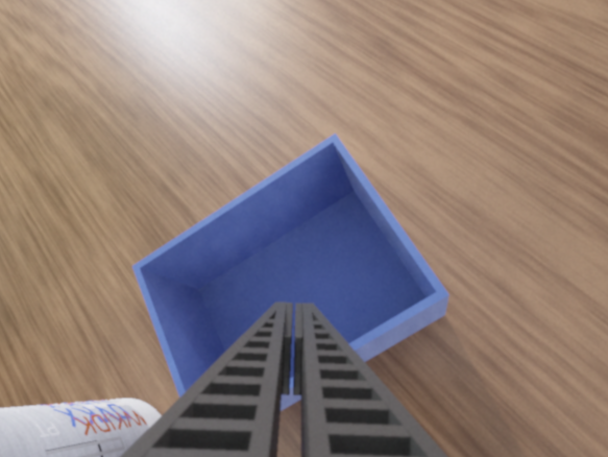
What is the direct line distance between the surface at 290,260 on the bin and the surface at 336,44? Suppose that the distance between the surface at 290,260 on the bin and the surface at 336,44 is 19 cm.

19 cm

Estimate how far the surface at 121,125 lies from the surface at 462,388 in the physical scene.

36.4 cm

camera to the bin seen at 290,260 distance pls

30.9 cm

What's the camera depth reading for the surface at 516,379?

25 cm

